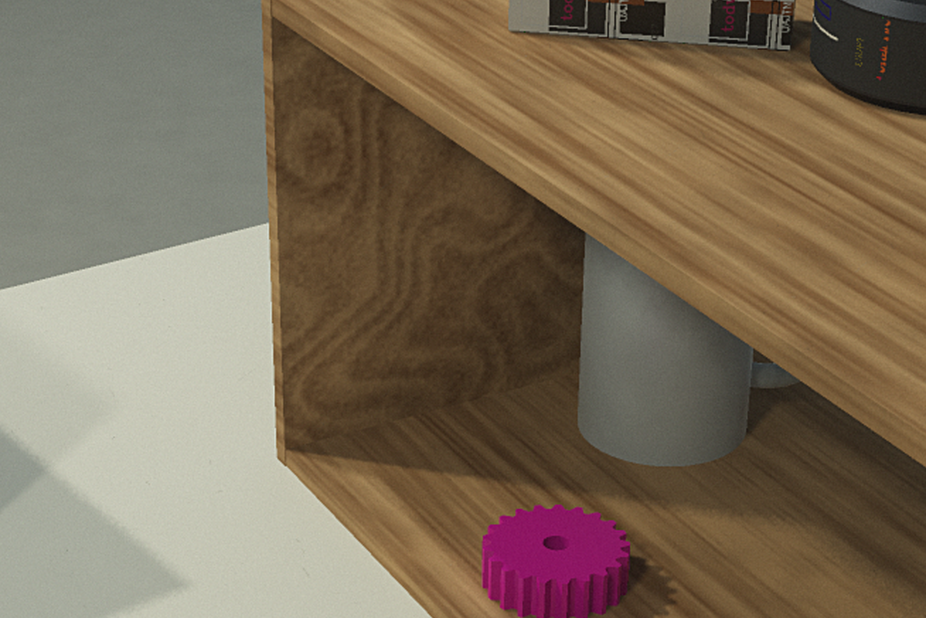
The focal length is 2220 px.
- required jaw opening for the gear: 5.1 cm
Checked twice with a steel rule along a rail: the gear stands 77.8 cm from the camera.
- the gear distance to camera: 77.8 cm
